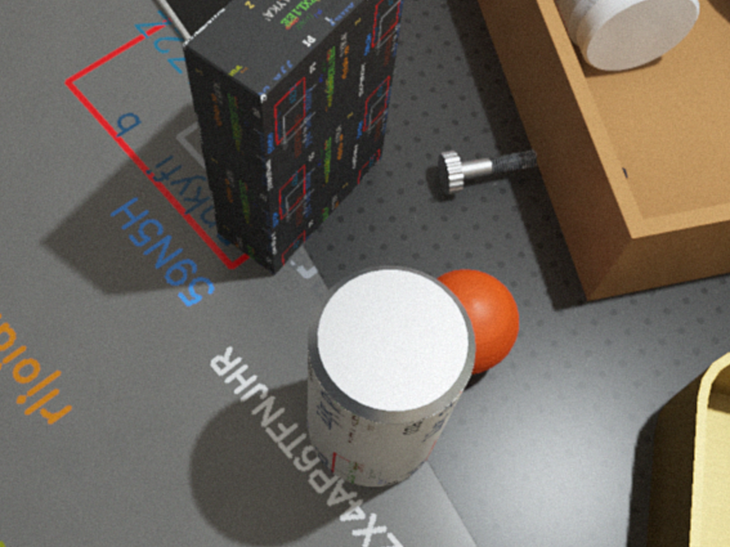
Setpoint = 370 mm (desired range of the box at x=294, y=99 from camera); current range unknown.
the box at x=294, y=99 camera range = 374 mm
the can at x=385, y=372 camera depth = 346 mm
